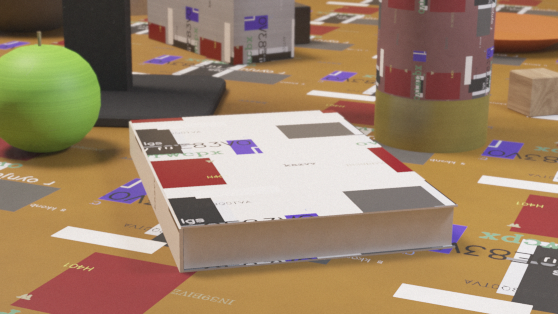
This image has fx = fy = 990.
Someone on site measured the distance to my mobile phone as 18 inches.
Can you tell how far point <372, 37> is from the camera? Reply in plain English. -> 48.8 inches, roughly.
